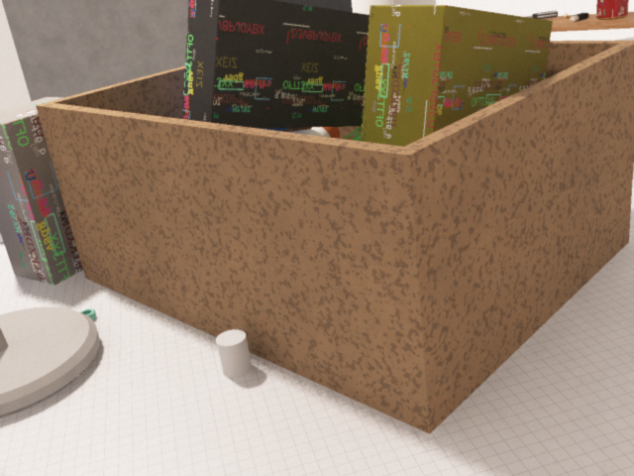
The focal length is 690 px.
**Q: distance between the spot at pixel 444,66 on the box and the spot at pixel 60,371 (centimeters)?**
From the spot at pixel 444,66 on the box to the spot at pixel 60,371 it is 33.5 cm.

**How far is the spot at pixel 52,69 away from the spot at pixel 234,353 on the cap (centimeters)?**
The Euclidean distance from the spot at pixel 234,353 on the cap to the spot at pixel 52,69 measures 246.6 cm.

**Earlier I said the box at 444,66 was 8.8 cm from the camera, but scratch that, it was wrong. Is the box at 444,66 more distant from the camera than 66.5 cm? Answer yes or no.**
No.

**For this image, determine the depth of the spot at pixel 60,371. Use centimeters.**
The spot at pixel 60,371 has a depth from the camera of 48.7 cm.

